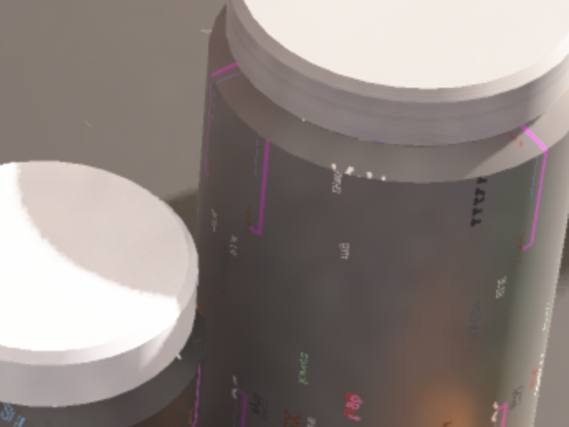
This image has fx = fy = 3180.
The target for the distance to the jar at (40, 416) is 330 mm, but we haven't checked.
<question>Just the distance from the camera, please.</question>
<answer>617 mm</answer>
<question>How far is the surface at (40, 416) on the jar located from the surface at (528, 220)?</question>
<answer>114 mm</answer>
